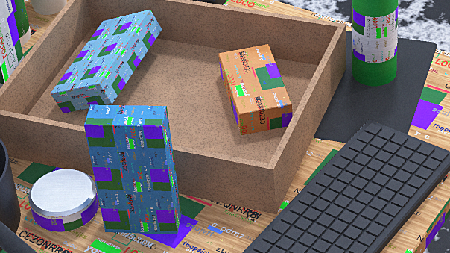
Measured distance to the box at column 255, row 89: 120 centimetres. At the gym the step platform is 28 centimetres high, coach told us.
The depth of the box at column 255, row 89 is 120 centimetres.
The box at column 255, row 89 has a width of 6 centimetres.
